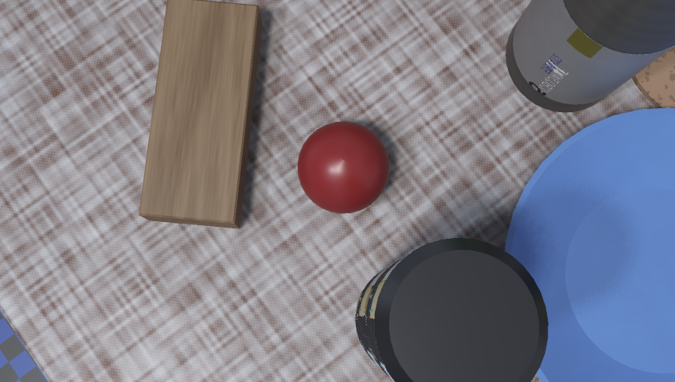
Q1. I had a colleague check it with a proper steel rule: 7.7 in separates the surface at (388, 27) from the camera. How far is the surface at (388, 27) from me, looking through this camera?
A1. 7.7 in

